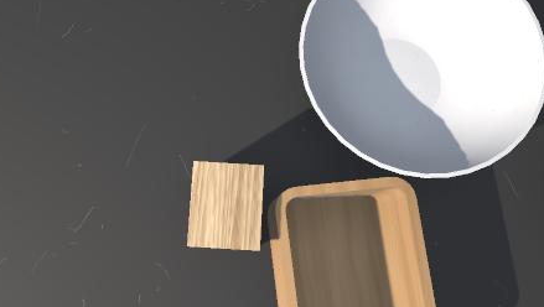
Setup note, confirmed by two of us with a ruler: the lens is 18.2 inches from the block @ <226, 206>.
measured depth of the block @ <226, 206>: 18.2 inches
